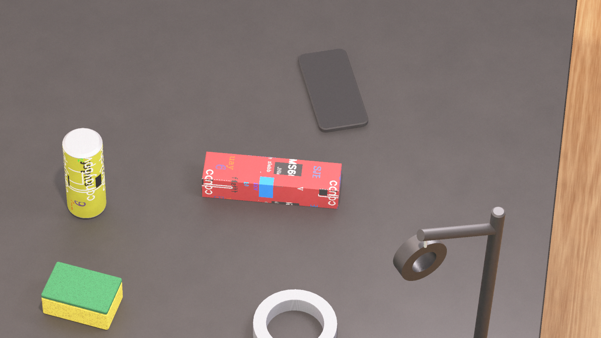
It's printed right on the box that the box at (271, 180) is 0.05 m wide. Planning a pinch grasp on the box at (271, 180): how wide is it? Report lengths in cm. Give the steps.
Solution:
Physical size = 5.0 cm (given)
Answer: 5.0 cm
